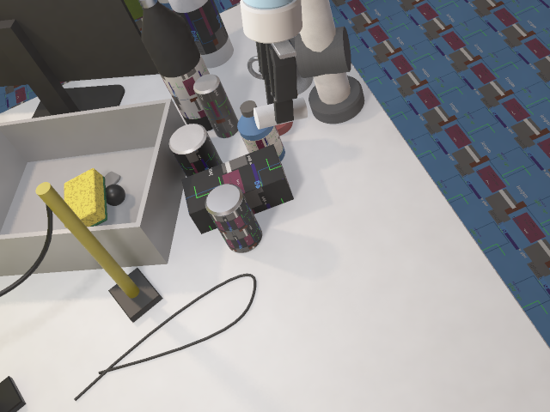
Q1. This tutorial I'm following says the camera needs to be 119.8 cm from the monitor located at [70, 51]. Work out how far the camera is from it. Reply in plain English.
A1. The monitor located at [70, 51] is at a depth of 138.6 cm.

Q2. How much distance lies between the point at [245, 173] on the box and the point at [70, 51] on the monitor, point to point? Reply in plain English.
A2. Between the point at [245, 173] on the box and the point at [70, 51] on the monitor, the distance is 47 cm.

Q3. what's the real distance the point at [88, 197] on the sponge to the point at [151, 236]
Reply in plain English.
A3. The straight-line distance between the point at [88, 197] on the sponge and the point at [151, 236] is 18.3 cm.

